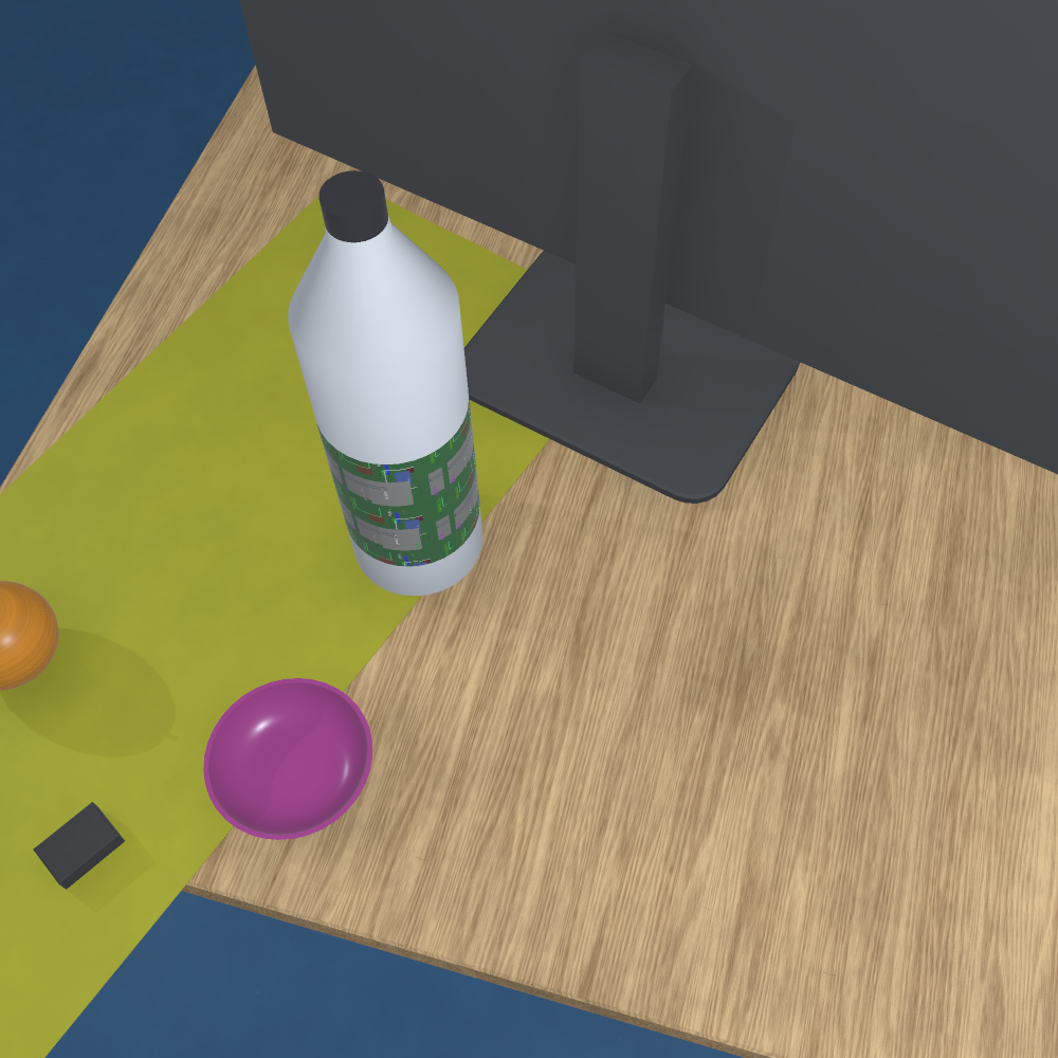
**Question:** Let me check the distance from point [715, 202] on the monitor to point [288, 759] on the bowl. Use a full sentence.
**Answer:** Between point [715, 202] on the monitor and point [288, 759] on the bowl, the distance is 421 millimetres.

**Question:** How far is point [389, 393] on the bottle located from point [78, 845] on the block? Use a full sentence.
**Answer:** In the real scene, point [389, 393] on the bottle and point [78, 845] on the block are separated by 330 millimetres, point to point.

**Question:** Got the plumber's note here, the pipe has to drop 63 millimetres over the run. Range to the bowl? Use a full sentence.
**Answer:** The depth at the bowl is 730 millimetres.

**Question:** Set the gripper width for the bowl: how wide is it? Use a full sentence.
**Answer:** Measured across, the bowl comes to 100 millimetres.

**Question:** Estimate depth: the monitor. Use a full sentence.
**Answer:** Along the camera's viewing axis, the monitor is 704 millimetres out.

